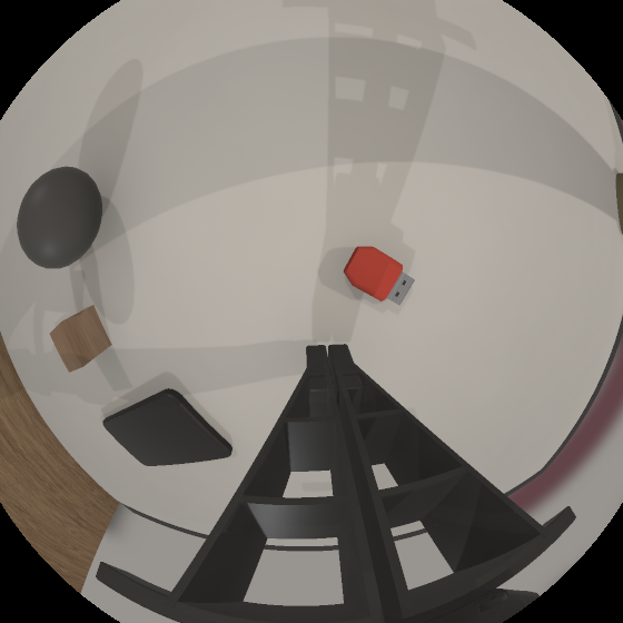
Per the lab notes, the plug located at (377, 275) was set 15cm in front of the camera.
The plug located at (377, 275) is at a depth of 15cm.
